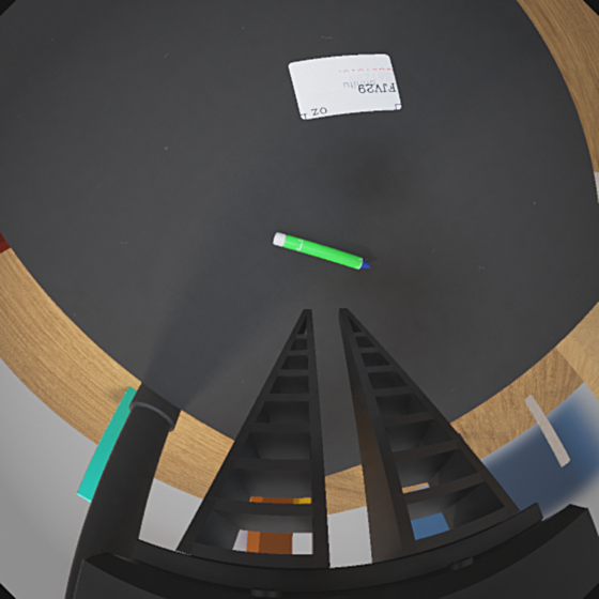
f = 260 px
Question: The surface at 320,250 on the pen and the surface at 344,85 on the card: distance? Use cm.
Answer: 14.9

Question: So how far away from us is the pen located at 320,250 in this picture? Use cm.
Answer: 22.1

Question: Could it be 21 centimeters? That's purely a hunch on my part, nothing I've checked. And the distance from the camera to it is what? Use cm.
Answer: 22.1

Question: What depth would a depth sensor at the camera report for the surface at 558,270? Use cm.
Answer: 23.2

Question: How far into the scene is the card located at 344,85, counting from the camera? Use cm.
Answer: 15.5

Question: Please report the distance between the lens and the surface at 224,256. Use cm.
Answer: 23.4

